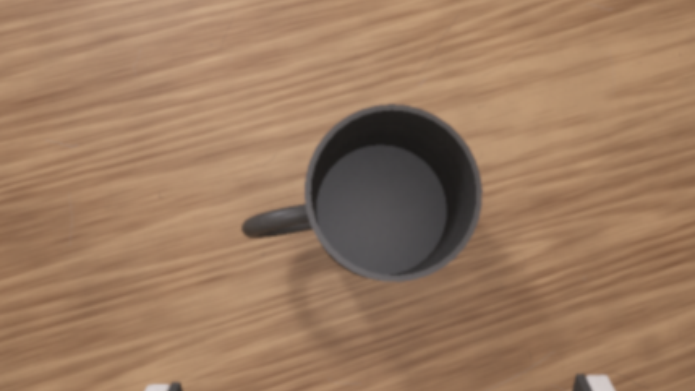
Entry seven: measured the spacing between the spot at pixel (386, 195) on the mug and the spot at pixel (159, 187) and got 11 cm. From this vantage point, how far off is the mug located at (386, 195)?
That's 26.3 cm.
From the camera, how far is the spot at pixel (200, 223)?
The camera is 26.3 cm from the spot at pixel (200, 223).
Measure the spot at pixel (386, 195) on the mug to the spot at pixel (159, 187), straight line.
I get 11 cm.
